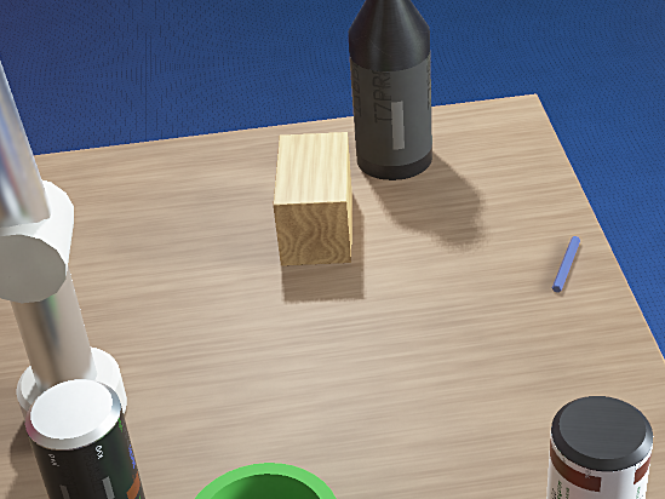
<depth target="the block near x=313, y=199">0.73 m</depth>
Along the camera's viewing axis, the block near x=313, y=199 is 0.73 m out.
